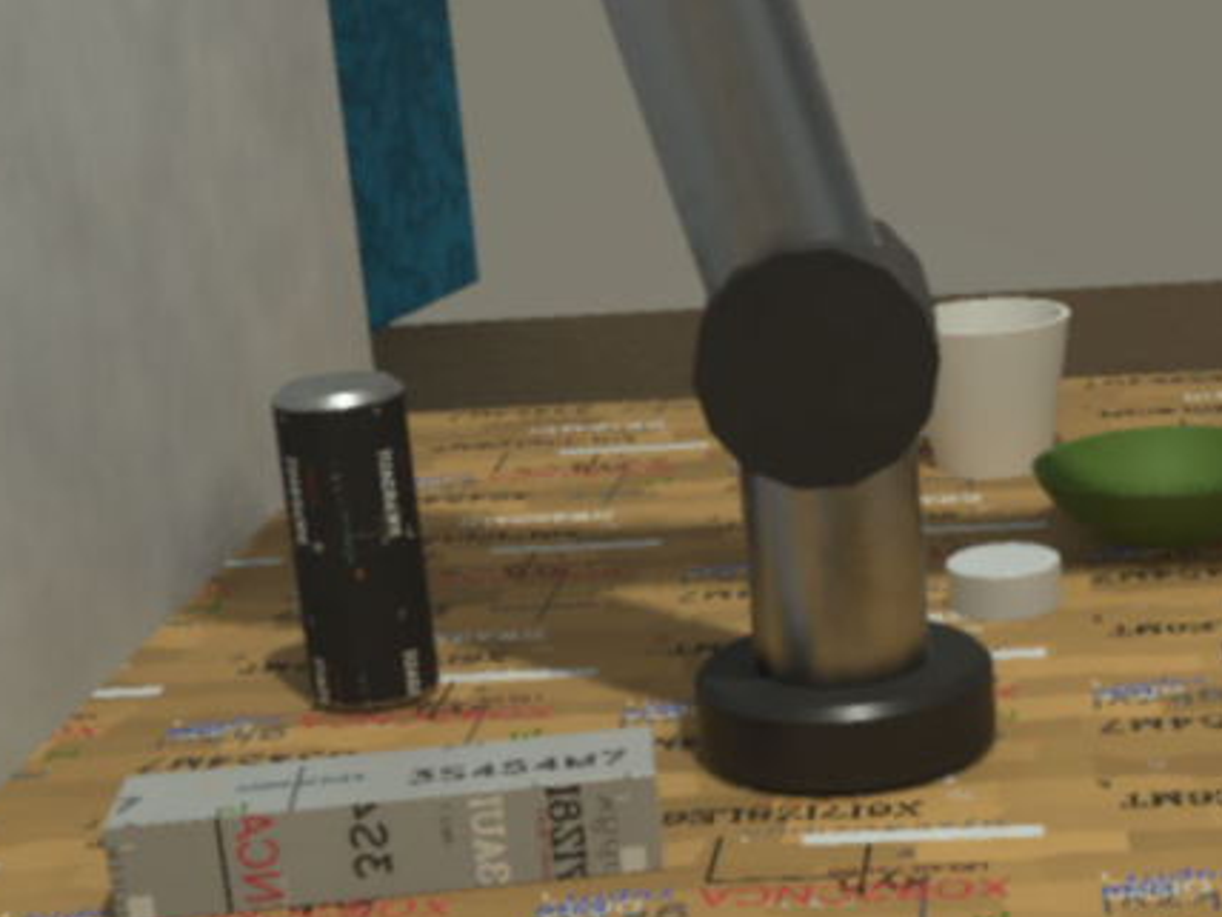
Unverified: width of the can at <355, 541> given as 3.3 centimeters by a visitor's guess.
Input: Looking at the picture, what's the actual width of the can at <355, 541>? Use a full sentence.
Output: The true width of the can at <355, 541> is 5.1 centimeters.
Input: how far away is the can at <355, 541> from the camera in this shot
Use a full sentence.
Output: The distance from the camera to the can at <355, 541> is 106.6 centimeters.
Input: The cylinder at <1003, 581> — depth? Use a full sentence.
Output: Relative to the camera, the cylinder at <1003, 581> sits at a depth of 114.3 centimeters.
